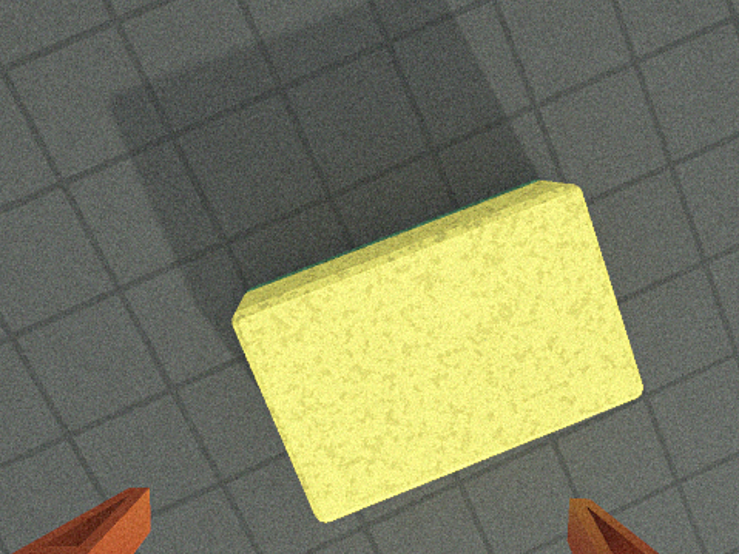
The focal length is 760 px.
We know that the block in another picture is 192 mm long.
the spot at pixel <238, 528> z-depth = 251 mm
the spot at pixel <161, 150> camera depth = 231 mm
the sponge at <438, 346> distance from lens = 207 mm
